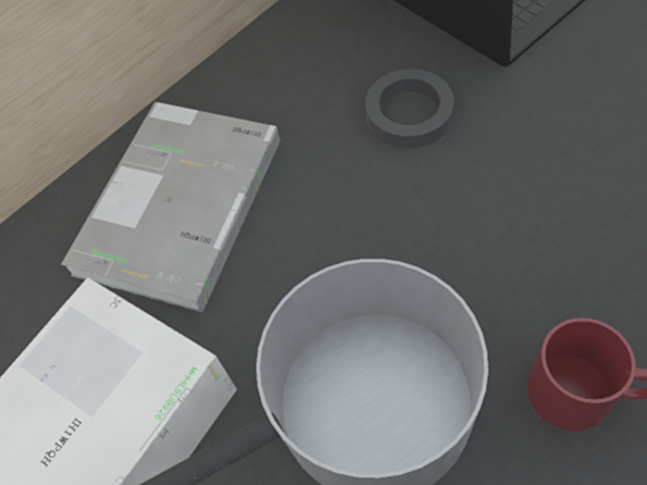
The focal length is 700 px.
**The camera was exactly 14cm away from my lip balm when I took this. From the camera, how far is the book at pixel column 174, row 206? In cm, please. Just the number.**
82

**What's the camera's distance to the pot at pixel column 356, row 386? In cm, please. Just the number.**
71

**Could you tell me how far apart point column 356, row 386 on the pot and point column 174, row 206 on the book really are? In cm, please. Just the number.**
30

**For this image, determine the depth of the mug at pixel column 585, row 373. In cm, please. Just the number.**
69

